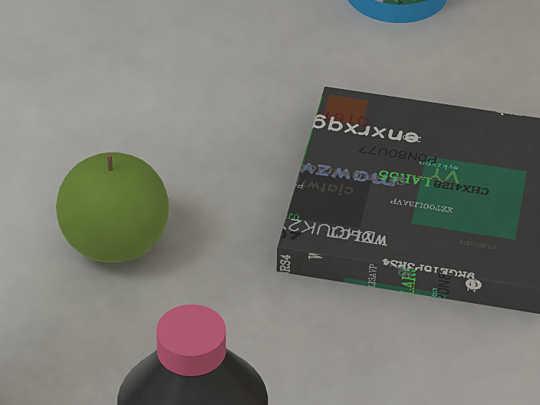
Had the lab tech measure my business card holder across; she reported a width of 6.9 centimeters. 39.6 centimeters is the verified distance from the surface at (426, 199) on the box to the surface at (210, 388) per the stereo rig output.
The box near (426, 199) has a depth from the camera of 149.9 centimeters.
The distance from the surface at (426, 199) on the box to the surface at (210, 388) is 39.6 centimeters.
